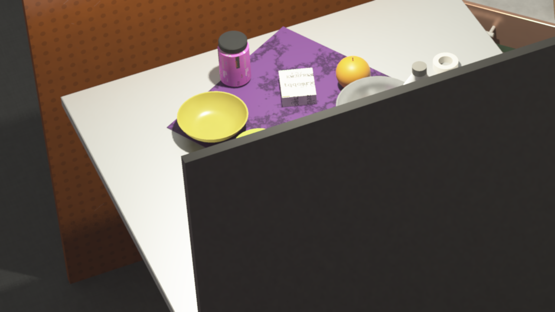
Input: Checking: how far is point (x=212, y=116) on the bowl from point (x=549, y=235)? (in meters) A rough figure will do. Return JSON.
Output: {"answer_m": 0.8}
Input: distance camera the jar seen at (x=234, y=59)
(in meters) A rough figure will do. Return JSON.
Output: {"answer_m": 4.7}
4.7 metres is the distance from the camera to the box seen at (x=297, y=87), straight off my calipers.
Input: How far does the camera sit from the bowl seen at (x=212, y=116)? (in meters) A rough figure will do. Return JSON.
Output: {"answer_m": 4.7}
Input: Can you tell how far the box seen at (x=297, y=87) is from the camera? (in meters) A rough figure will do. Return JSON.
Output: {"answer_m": 4.7}
